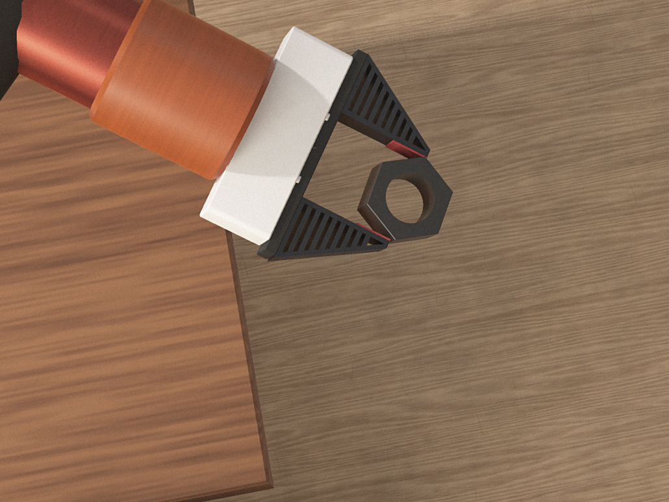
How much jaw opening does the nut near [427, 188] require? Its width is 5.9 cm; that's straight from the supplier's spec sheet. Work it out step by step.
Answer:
Real size ≈ 5.9 cm (from the question)
No estimate is needed, so the answer is 5.9 cm.
